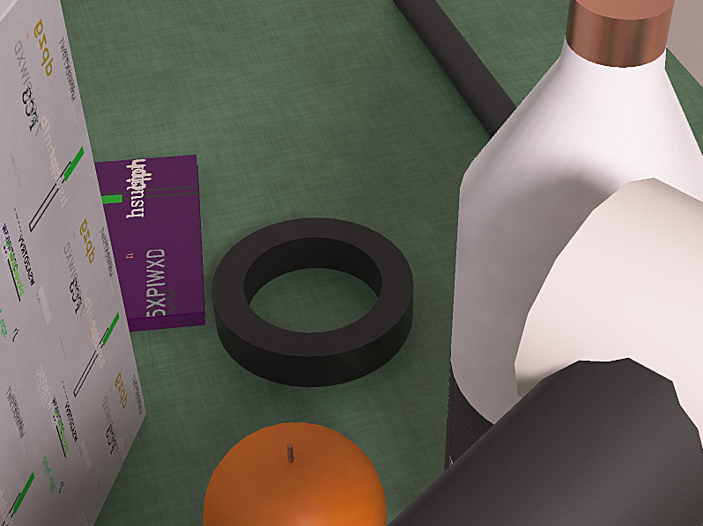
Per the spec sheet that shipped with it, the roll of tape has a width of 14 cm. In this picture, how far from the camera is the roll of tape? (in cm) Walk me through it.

Actual size ≈ 14.0 cm (from the question)
Opposite edges: (213, 302), (412, 302)
Apparent size = 412 − 213 = 199 px
Focal length ≈ 1260 px
Distance from the camera = focal length × actual size ÷ apparent size = 1260 × 14.0 ÷ 199 = 88.6 cm
